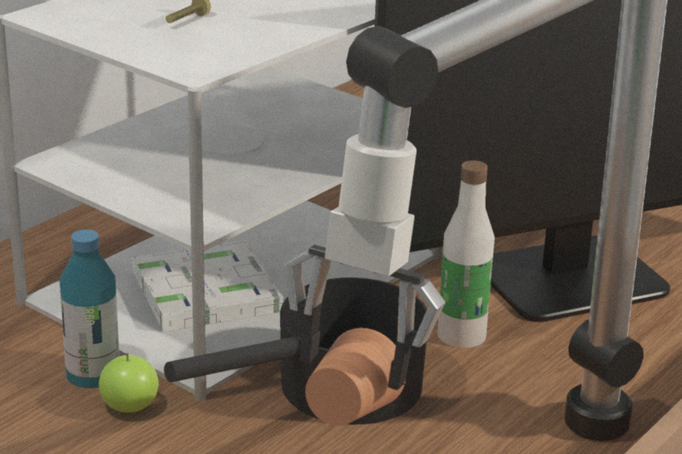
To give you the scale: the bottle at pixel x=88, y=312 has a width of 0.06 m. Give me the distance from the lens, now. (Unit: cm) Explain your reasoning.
Actual size = 6.0 cm (given)
Endpoints: (61, 310), (116, 307)
Apparent size = √((116 - 61)² + (310 - 307)²) = 55 px
Focal length ≈ 1480 px
Distance = focal length × actual size / apparent size = 1480 × 6.0 / 55 = 161.5 cm
